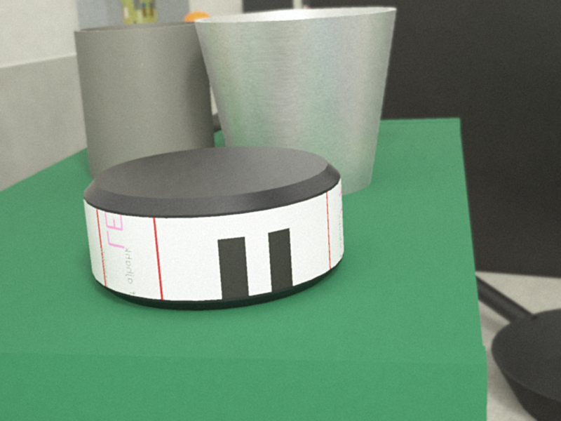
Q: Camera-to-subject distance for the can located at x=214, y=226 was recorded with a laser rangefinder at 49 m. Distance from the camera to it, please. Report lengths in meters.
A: 49 m can't be right. It looks like about 0.249 m.
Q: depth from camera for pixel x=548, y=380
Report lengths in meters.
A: 0.852 m
